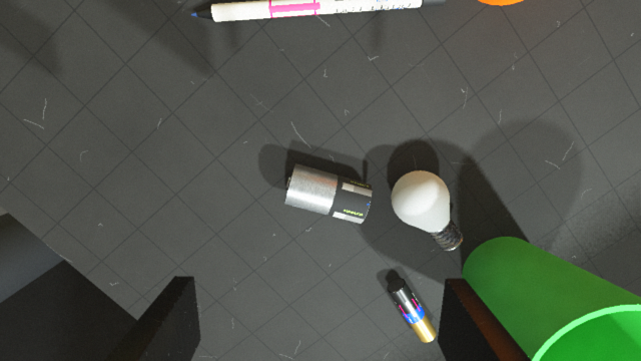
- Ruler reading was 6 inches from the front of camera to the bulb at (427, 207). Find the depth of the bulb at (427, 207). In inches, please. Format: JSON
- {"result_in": 6}
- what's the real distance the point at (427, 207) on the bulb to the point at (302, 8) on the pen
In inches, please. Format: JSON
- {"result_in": 4}
